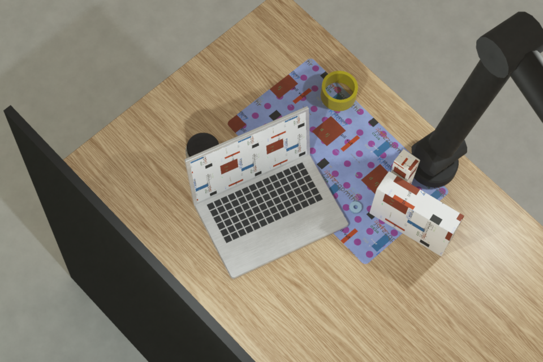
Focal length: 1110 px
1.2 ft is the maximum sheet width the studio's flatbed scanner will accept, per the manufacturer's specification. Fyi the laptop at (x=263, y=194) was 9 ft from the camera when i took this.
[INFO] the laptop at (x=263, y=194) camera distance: 9 ft
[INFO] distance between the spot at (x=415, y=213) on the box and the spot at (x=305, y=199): 1 ft
